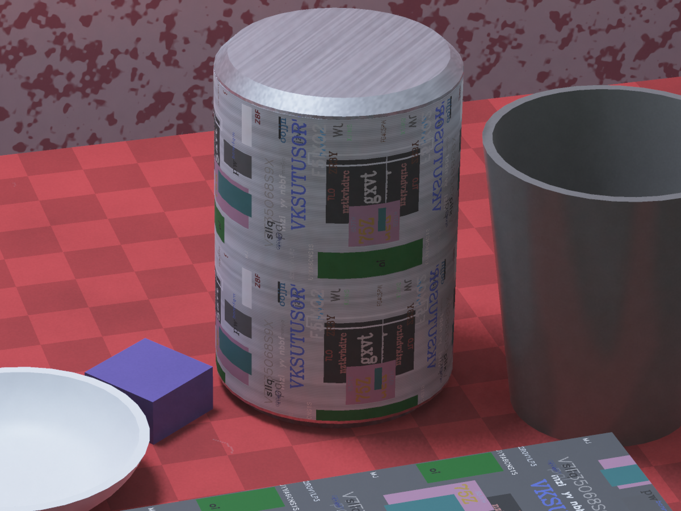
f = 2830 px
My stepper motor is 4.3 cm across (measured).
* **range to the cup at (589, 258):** 81.1 cm.
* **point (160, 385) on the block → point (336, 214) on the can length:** 7.9 cm.
